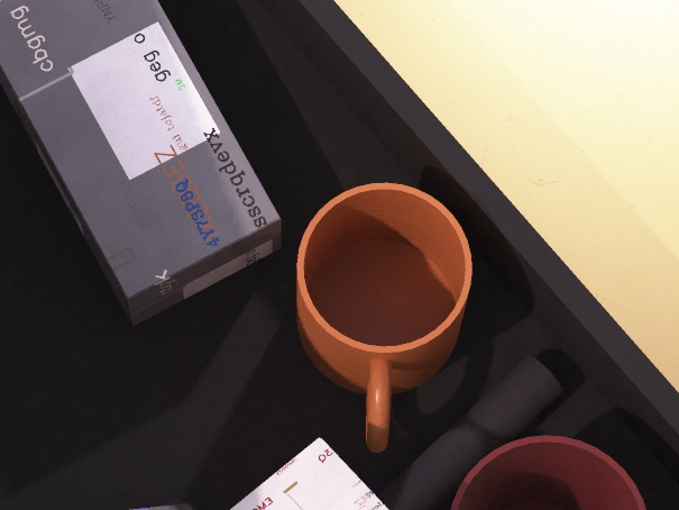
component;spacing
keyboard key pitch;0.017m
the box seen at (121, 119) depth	1.44m
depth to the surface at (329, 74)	1.49m
